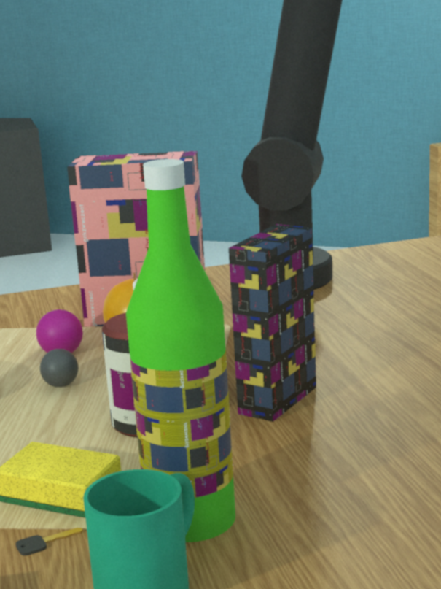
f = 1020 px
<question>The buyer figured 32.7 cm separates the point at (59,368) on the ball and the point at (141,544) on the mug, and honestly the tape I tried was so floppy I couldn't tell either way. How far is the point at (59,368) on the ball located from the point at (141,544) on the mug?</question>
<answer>43.1 cm</answer>
